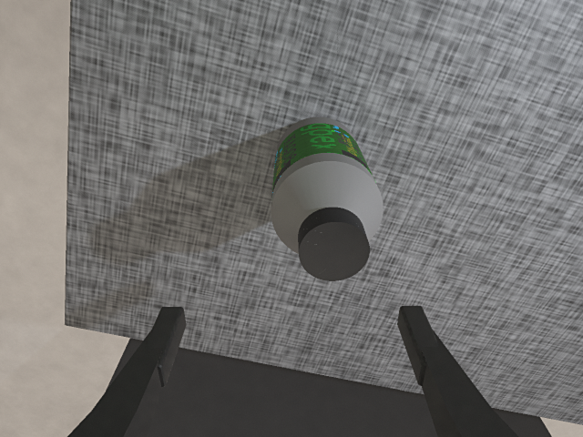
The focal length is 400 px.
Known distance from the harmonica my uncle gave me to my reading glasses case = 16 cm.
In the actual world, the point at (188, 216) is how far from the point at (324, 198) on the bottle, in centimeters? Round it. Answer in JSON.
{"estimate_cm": 14}
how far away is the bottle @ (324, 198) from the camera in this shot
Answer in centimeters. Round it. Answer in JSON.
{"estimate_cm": 18}
